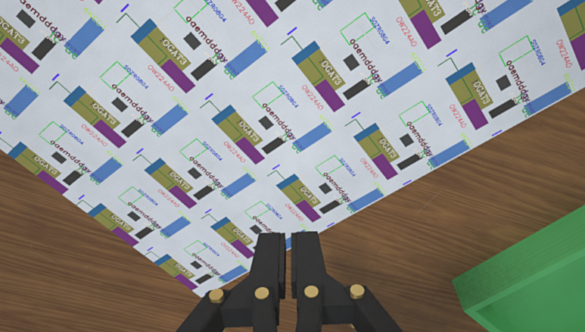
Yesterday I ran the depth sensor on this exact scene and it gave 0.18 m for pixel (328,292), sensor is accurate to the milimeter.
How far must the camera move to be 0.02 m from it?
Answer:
0.16 m
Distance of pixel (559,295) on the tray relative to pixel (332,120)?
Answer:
0.291 m
